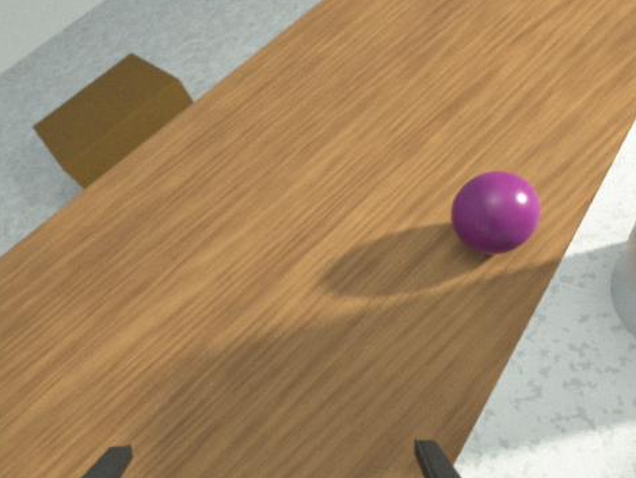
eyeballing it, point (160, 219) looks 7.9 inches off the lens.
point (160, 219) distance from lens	12.6 inches
